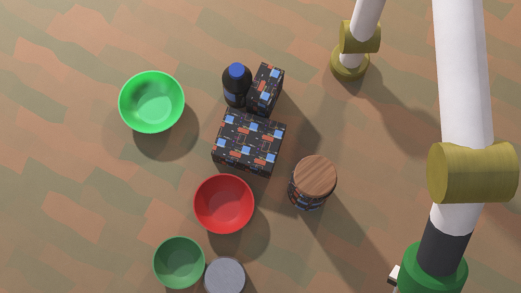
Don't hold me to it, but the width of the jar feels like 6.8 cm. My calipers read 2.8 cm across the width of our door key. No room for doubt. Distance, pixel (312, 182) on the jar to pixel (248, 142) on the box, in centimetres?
16.8 cm
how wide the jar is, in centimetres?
Just about 7.9 cm.
